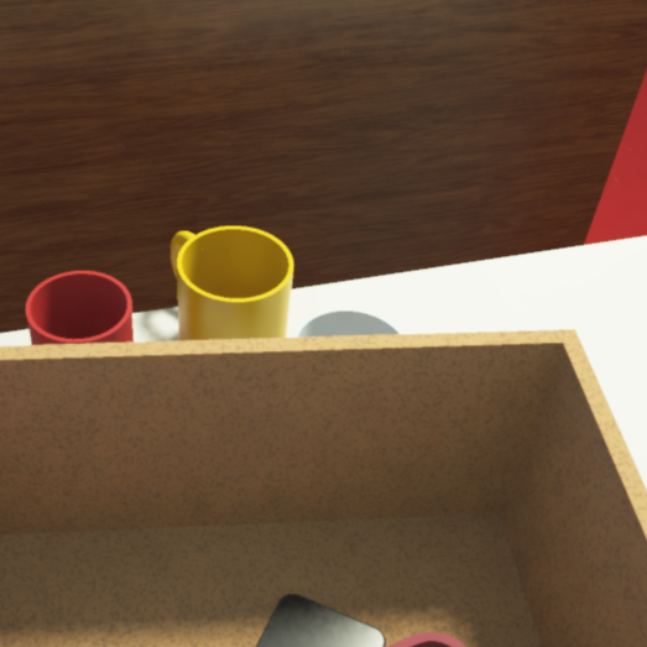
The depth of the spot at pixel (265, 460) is 63.3cm.
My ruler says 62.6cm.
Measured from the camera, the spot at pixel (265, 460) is 62.6cm away.
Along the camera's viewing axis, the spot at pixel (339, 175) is 113.9cm out.
